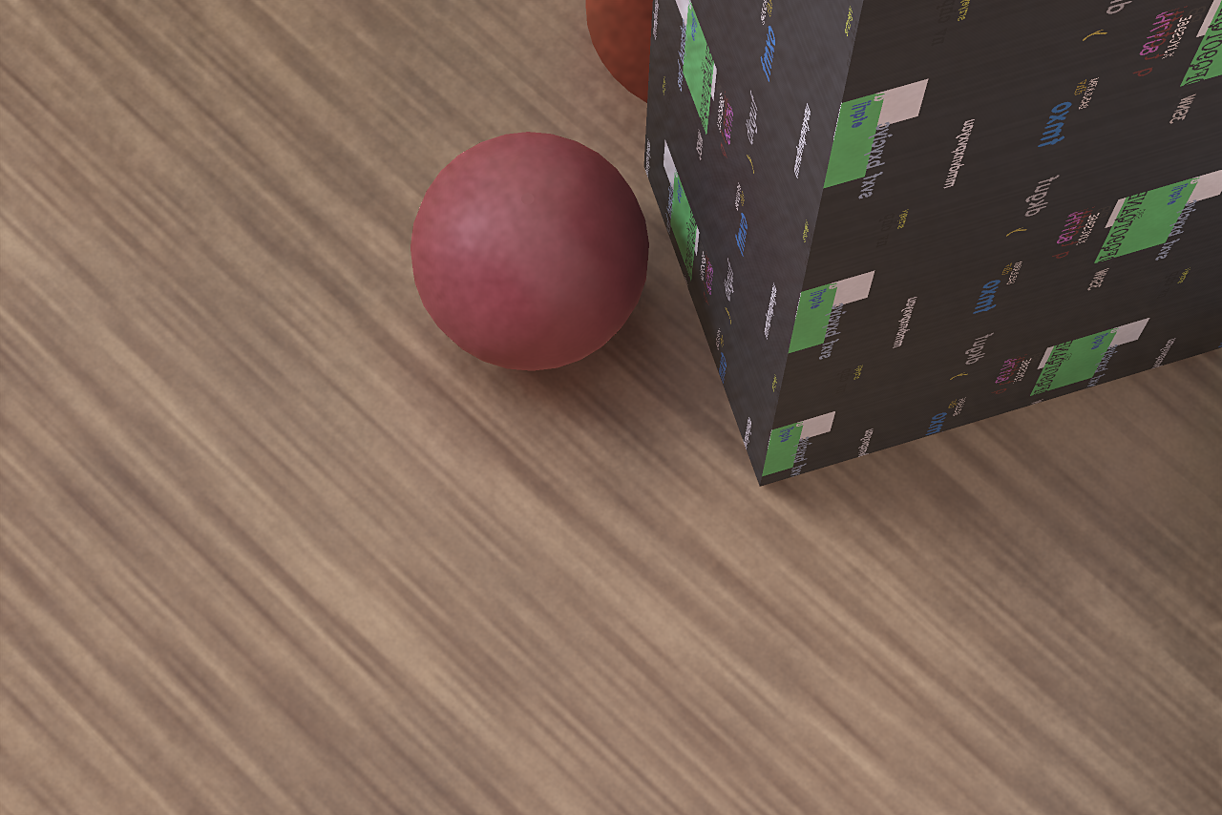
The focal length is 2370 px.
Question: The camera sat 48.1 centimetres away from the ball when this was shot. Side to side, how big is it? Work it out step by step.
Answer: Depth = 48.1 cm (your figure)
Endpoints: (412, 241), (647, 261)
Size in pixels = √((647 − 412)² + (261 − 241)²) = 236 px
True size = depth × size in pixels / focal length = 48.1 × 236 / 2370 = 4.8 cm
